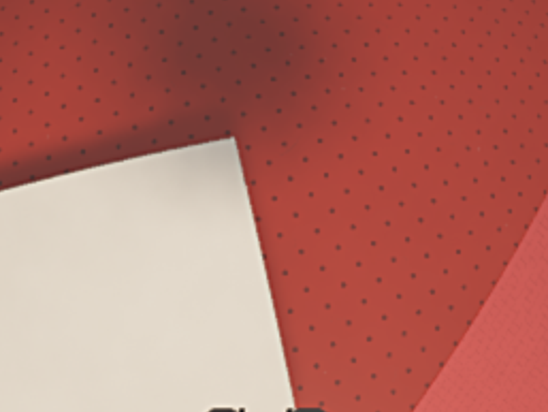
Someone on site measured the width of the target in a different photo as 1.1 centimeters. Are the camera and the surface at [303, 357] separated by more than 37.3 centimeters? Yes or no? no
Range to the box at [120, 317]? 23.5 centimeters
